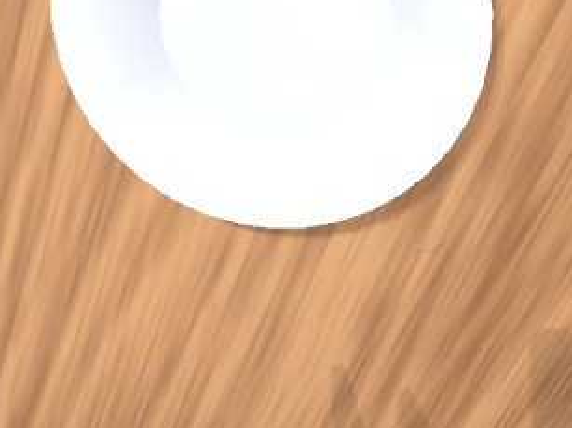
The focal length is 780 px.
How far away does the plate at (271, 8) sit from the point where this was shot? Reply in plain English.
Maybe 25.9 cm.
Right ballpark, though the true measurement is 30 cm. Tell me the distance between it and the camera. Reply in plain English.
30 cm from the camera.
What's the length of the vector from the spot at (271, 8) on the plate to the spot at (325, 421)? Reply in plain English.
Straight line: 21.2 cm.
